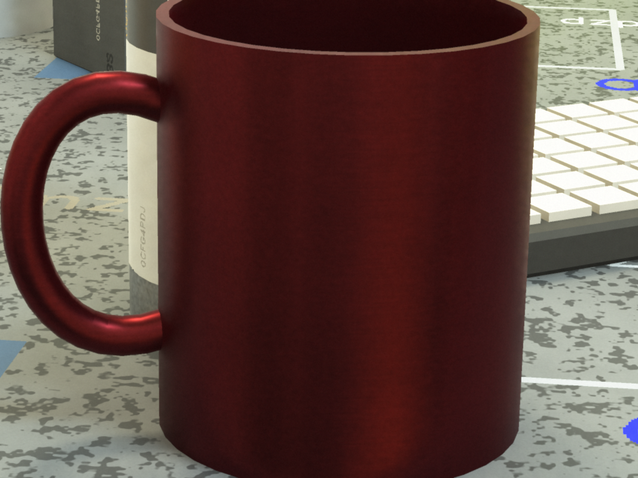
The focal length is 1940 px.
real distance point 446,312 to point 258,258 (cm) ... 4.4
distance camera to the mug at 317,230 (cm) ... 42.3
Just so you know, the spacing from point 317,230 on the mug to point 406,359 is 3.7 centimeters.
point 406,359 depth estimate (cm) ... 43.7
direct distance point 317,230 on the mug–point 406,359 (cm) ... 3.7
